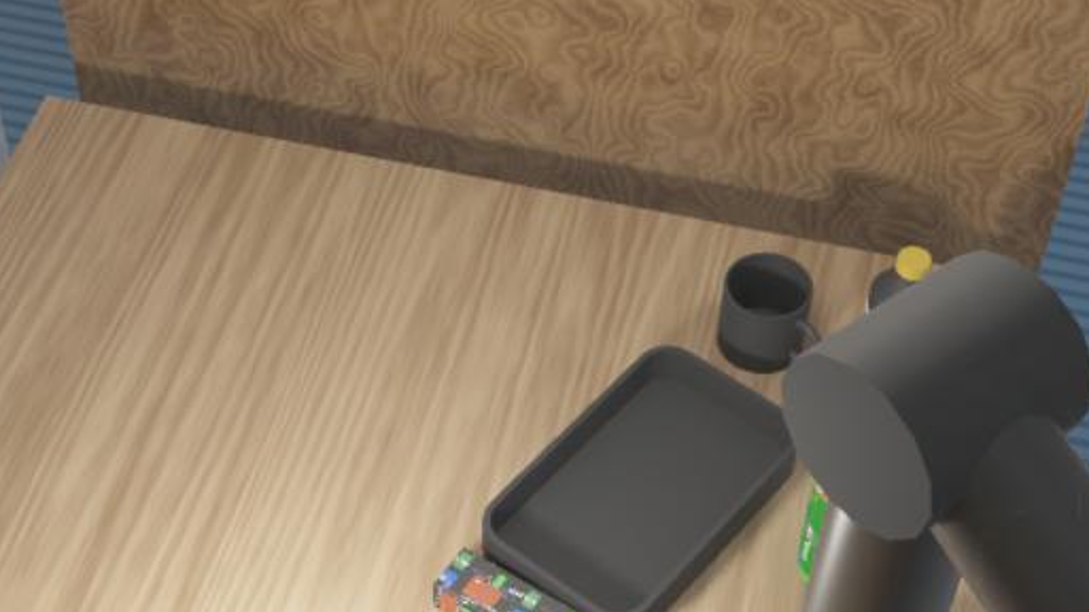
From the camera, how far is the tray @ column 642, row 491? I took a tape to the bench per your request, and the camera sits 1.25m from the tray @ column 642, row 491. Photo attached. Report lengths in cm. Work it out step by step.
Depth ~ 125.0 cm (from the question)
No estimate is needed, so the answer is 125.0 cm.
